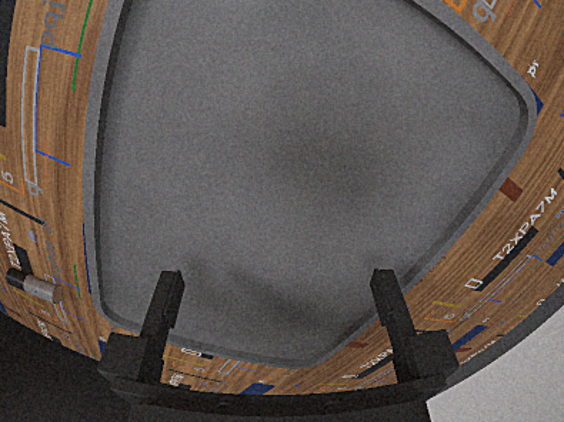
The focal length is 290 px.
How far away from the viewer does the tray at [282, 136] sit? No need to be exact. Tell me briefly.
The scene depth at the tray at [282, 136] is 13 cm.
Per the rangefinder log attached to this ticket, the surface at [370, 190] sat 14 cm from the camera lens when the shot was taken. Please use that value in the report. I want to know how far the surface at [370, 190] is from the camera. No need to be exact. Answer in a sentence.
The range from the camera to the surface at [370, 190] is 14 cm.
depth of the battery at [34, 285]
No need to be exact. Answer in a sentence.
The battery at [34, 285] has a depth from the camera of 18 cm.
